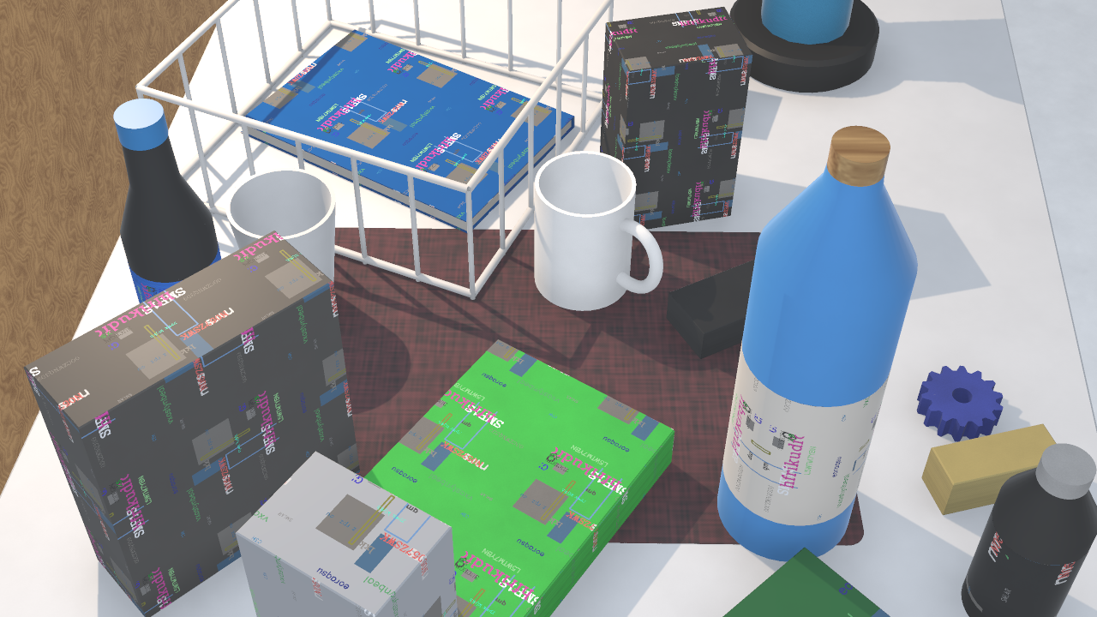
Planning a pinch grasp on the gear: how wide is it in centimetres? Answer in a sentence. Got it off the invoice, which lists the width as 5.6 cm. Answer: In reality, the gear is 5.6 cm wide.
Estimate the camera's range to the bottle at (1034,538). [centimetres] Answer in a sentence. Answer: The bottle at (1034,538) is at a depth of 80.7 cm.
